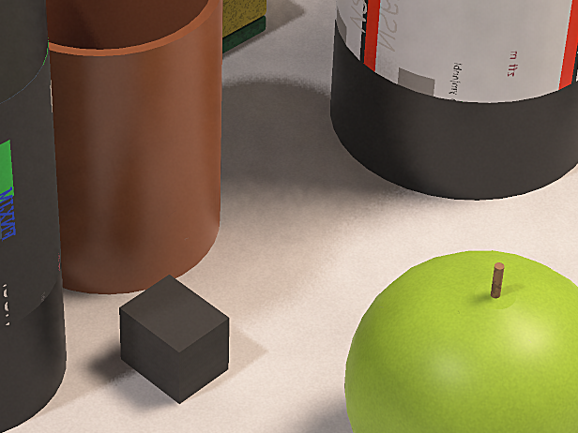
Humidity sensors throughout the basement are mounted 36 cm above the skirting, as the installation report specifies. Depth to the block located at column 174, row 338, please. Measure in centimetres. 55.6 cm
